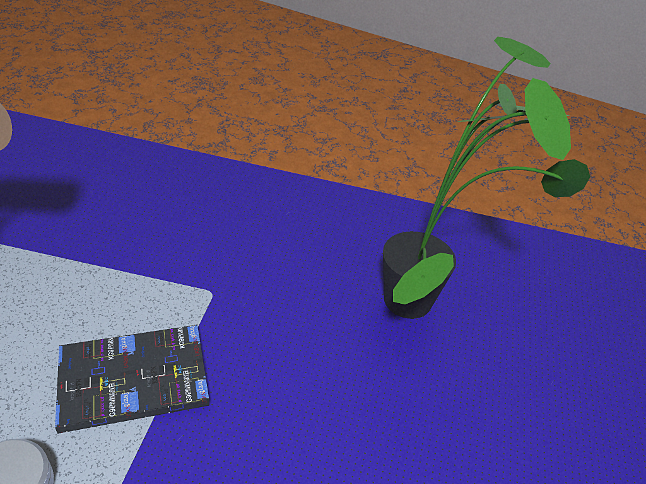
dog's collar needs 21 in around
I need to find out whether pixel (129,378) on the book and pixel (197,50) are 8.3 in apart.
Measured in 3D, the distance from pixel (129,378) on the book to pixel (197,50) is 112.4 in.
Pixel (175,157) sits 43.7 in from the camera.
